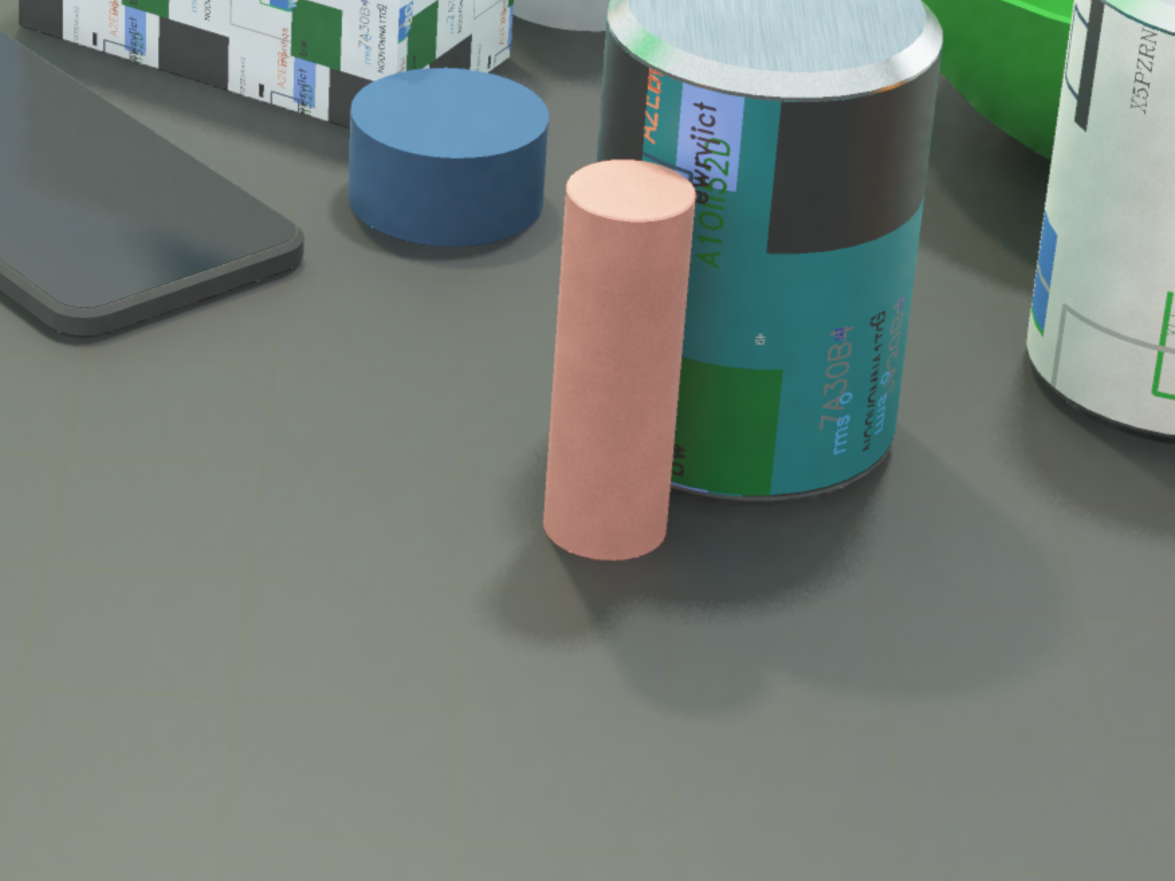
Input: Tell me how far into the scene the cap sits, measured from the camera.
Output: Roughly 937 millimeters.
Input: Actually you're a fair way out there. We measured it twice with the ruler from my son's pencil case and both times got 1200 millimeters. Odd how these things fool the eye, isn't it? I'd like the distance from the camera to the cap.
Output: It's 1200 millimeters away.
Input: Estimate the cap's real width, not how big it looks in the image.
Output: 64 millimeters
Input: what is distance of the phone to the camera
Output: 1225 millimeters.
